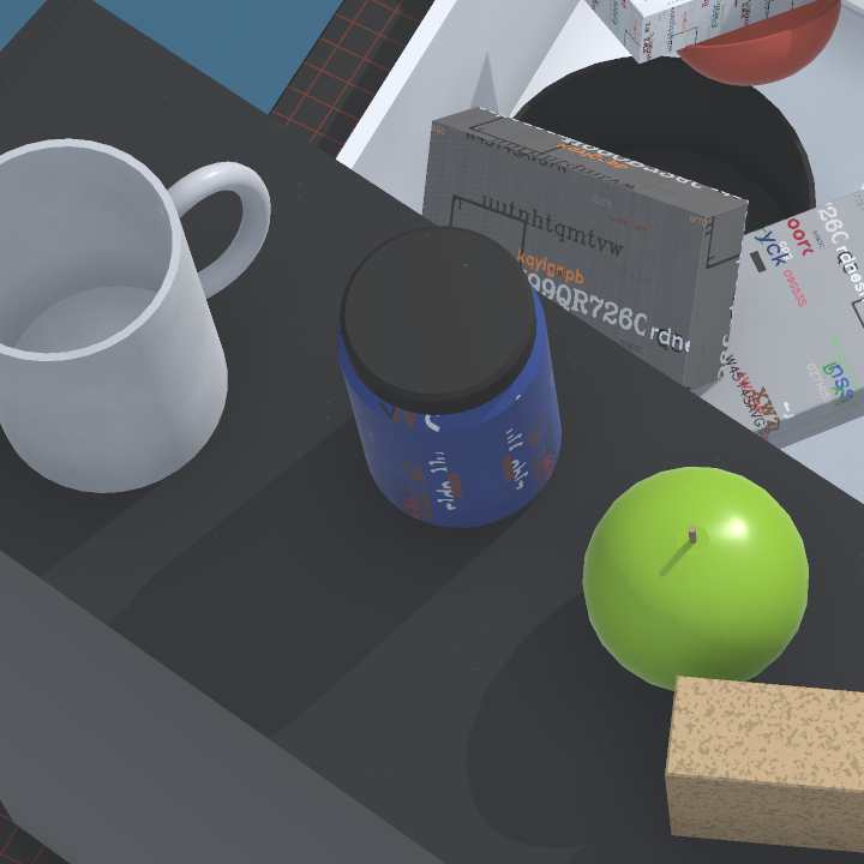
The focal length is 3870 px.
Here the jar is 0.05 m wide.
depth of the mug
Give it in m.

1.03

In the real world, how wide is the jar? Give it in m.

0.05

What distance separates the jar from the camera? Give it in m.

0.93

